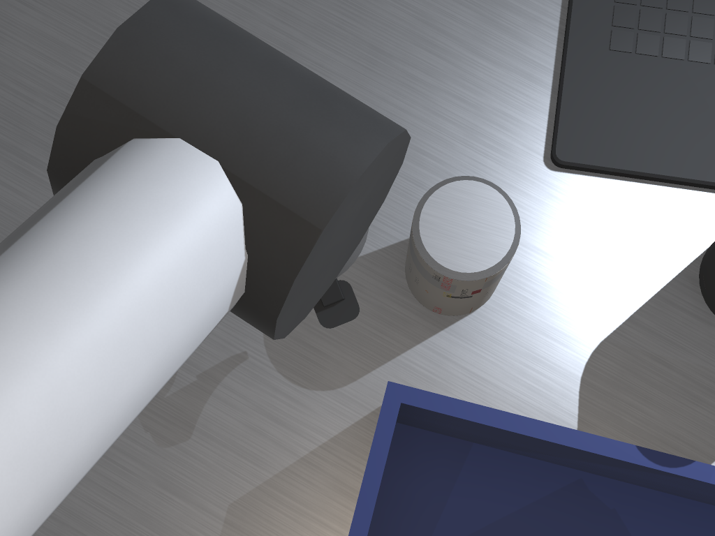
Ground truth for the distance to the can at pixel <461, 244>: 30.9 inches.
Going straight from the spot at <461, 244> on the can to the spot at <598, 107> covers 8.9 inches.
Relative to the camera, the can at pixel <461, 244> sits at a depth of 30.9 inches.
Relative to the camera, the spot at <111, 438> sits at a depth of 17.6 inches.
